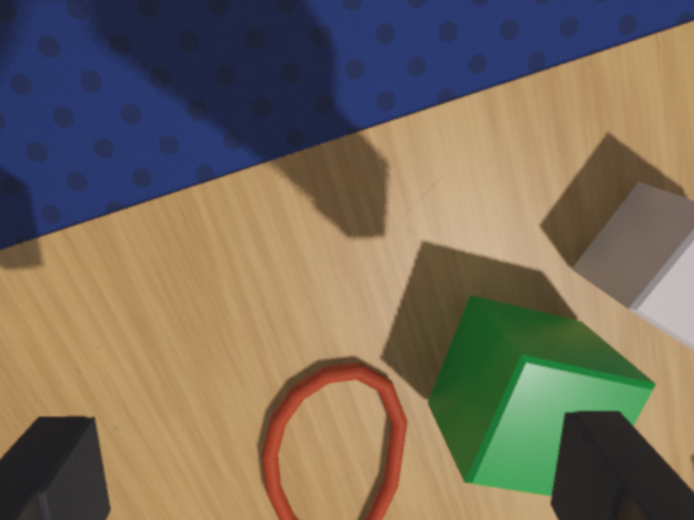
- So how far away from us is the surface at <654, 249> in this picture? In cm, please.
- Around 15.7 cm
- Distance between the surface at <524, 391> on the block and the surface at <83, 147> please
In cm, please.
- Around 13.5 cm
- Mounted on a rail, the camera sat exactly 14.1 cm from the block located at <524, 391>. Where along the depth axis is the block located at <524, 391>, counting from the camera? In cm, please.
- 14.1 cm
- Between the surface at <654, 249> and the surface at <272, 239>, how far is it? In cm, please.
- Around 10.3 cm
